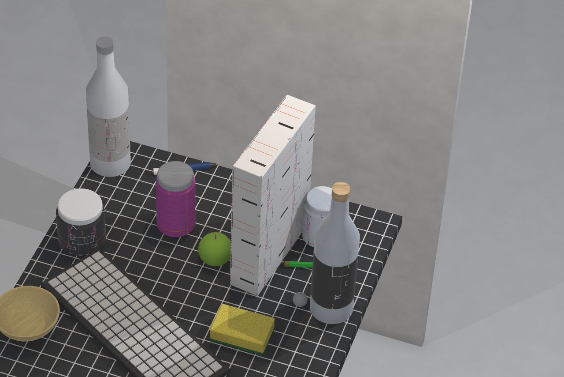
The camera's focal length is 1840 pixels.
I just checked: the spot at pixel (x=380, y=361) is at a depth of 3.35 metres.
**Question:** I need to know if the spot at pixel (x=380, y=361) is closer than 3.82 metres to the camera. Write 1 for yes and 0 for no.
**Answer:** 1

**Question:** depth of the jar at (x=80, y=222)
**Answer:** Approximately 2.62 metres

